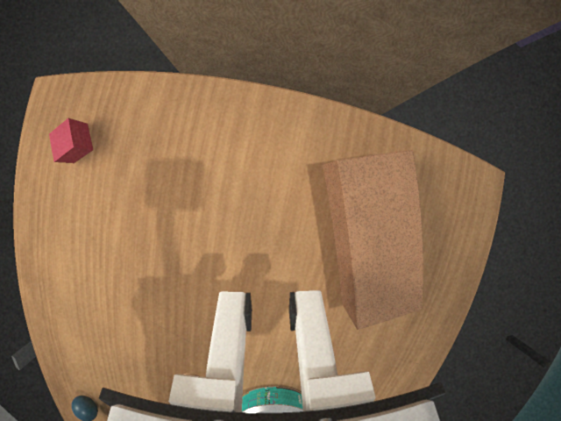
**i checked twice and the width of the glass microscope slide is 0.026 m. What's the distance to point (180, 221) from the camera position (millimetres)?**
Around 195 mm

